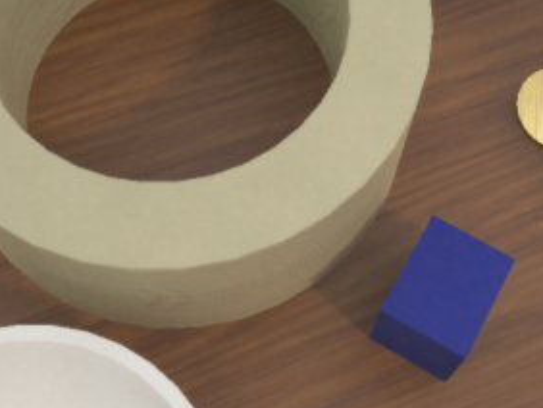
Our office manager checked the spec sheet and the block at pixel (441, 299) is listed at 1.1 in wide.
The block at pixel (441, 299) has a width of 1.1 in.
